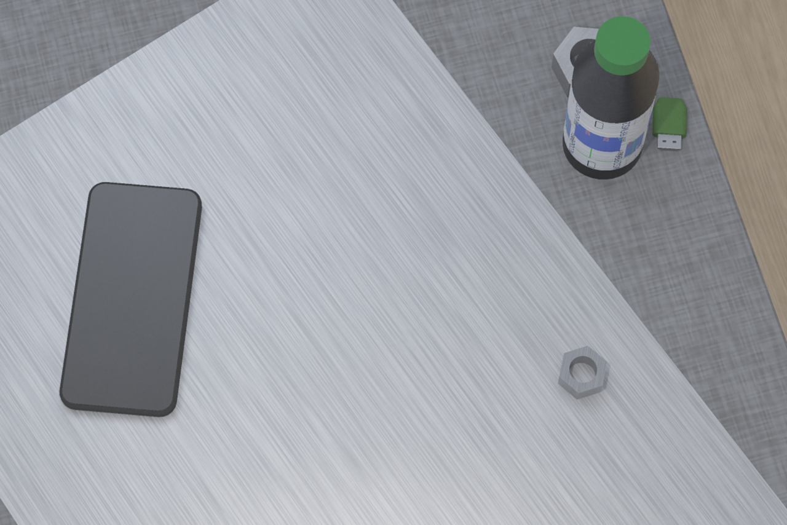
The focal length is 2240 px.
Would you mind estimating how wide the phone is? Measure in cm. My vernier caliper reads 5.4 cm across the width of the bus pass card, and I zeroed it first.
~7 cm.
